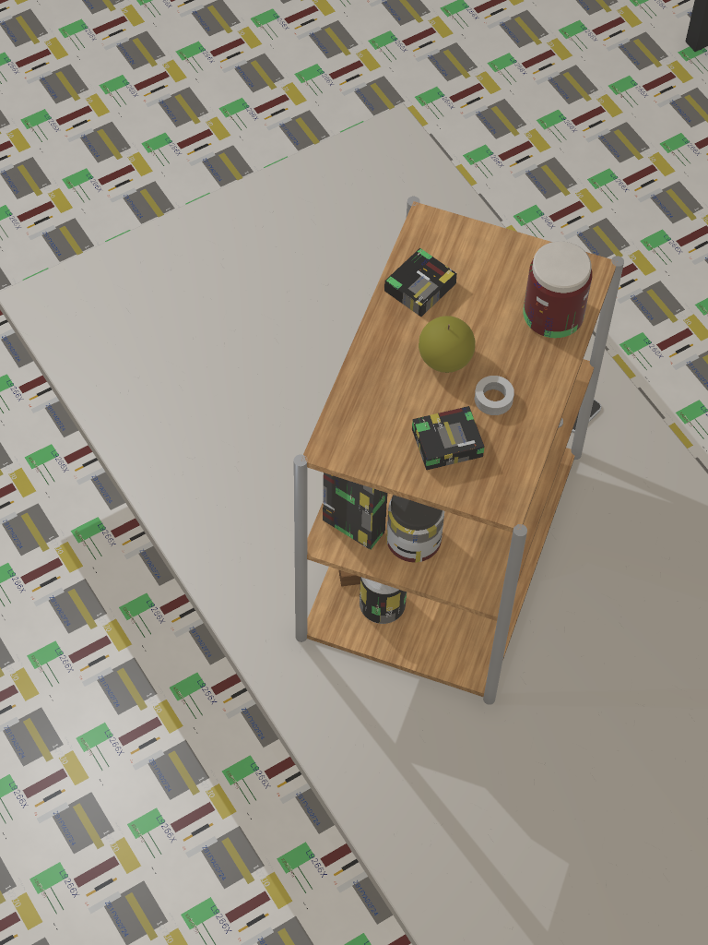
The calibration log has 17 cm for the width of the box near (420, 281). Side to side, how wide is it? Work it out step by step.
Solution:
Physical span ~ 17.0 cm (your figure)
No estimate is needed, so the answer is 17.0 cm.
